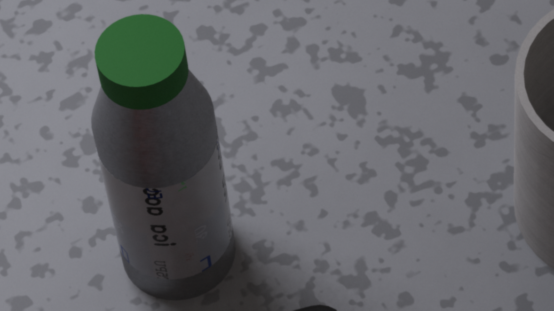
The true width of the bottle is 4.2 centimetres.
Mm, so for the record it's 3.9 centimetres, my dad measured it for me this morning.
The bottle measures 3.9 centimetres across.
